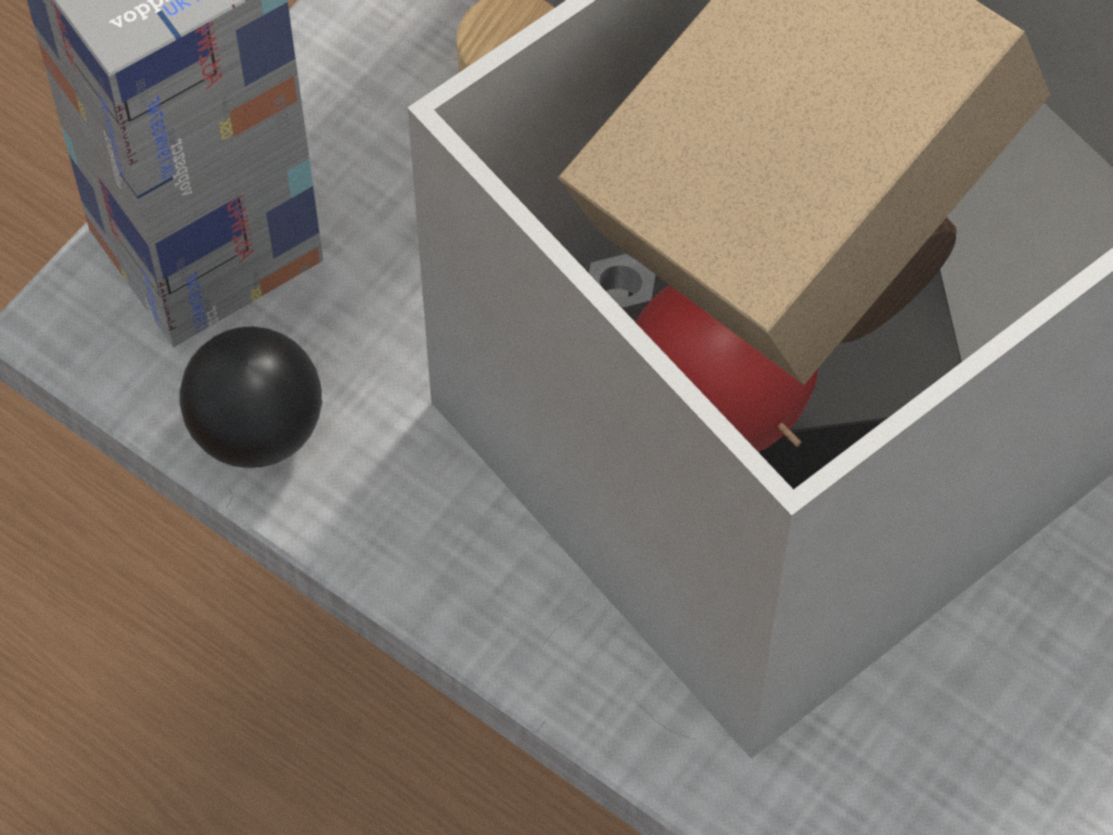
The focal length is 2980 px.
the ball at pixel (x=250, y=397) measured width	56 millimeters
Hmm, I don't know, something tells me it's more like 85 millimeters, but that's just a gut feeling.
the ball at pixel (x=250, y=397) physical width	56 millimeters
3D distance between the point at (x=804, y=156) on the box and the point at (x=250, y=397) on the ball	266 millimeters
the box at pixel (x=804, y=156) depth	1008 millimeters
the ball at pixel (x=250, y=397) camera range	1160 millimeters
